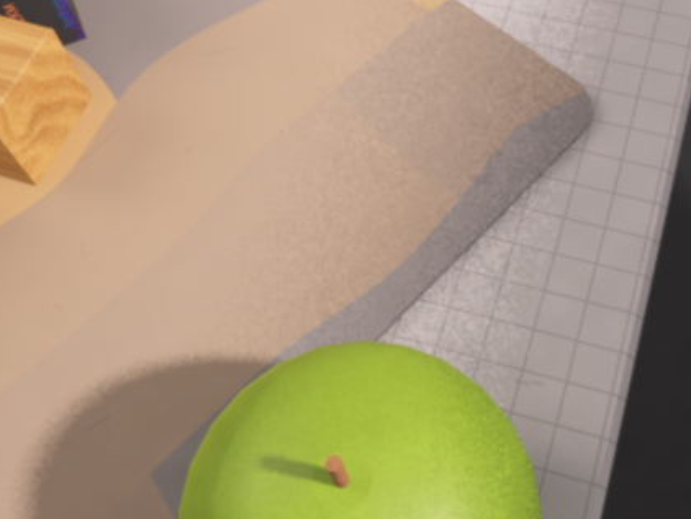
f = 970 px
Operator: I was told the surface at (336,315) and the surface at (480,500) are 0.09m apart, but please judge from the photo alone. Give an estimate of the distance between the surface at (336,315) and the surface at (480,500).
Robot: 0.08m
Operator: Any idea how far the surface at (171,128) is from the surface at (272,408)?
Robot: 0.12m
